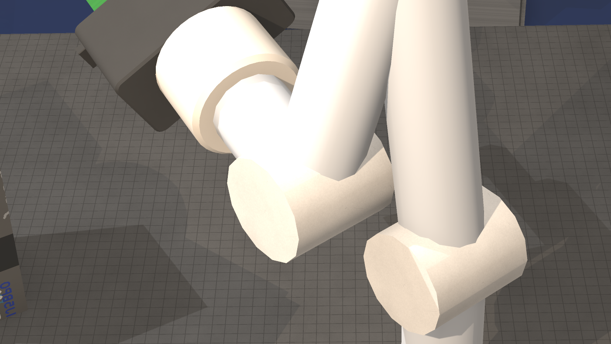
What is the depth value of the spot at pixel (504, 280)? 81.4 centimetres
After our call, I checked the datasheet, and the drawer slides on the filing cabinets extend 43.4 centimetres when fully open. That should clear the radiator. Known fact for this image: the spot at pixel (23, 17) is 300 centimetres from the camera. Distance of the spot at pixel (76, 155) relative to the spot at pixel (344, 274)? 27.1 centimetres
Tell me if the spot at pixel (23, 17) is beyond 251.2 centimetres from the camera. Yep
